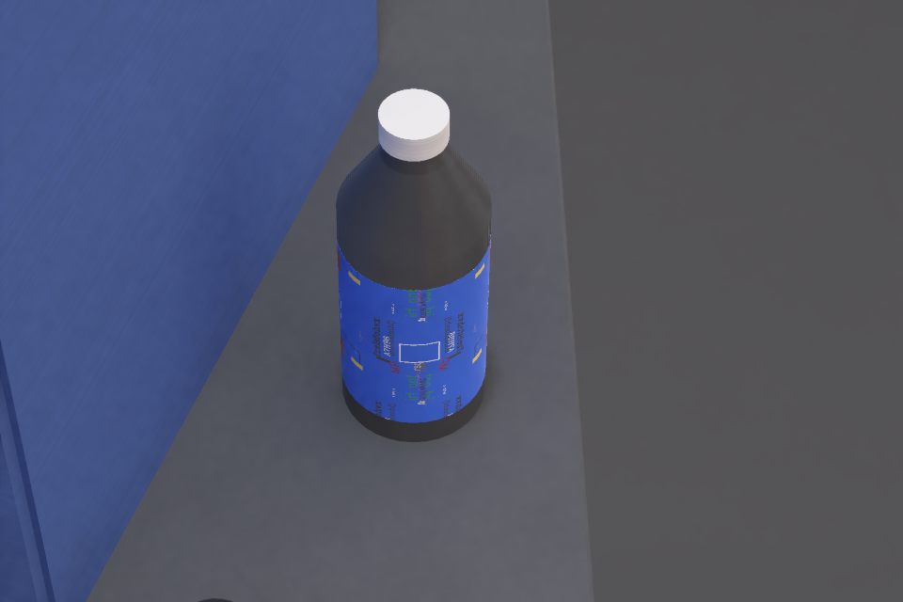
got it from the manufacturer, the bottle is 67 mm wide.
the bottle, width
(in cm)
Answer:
6.7cm
